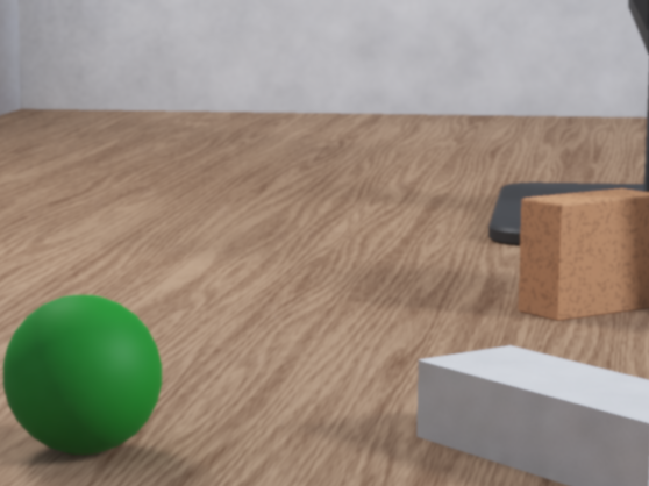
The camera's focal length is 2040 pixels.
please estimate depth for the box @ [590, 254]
959 mm
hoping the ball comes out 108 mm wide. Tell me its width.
55 mm
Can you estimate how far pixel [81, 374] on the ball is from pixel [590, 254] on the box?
354 mm
